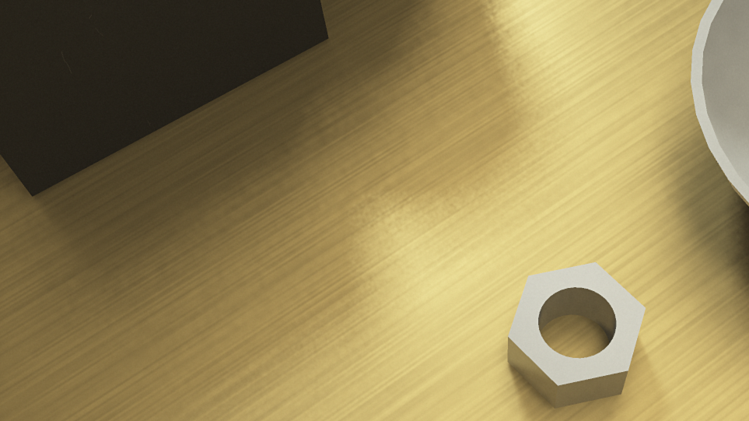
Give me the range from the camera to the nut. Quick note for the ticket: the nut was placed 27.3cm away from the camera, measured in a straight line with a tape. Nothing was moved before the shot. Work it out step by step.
Depth ~ 27.3 cm (given)
Answer: 27.3 cm
